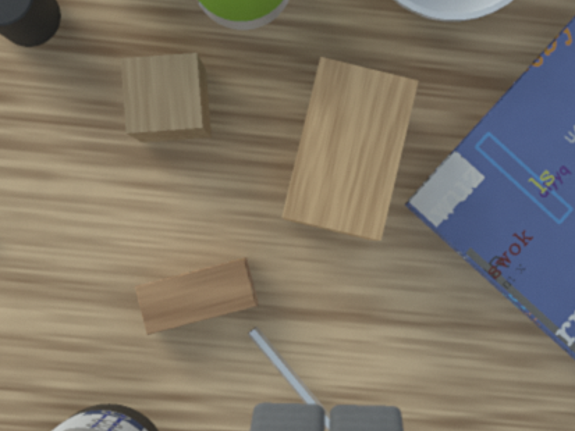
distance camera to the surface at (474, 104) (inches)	15
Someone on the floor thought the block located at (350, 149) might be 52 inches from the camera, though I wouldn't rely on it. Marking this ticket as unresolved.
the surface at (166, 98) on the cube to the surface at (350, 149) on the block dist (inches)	3
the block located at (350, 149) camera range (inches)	13
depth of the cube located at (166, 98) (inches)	14
